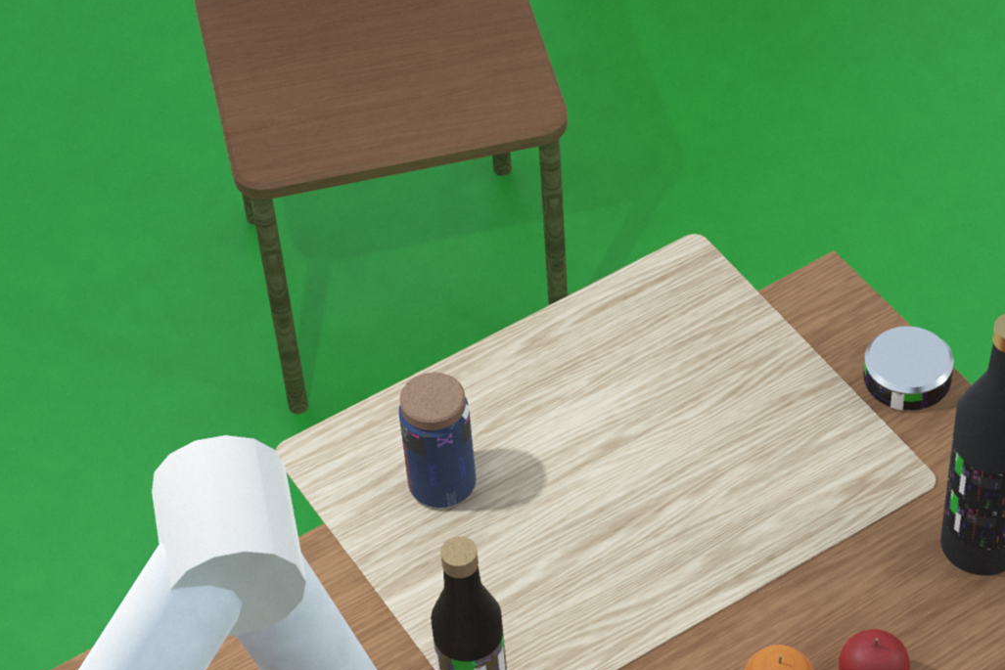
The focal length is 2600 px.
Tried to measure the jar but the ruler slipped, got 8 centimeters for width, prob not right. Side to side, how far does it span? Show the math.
Distance from the camera ≈ 237.2 cm
Opposite edges: (402, 443), (470, 436)
Apparent span = √((470 − 402)² + (443 − 436)²) = 68 px
Physical span = distance from the camera × apparent span / focal length = 237.2 × 68 / 2600 = 6.2 cm
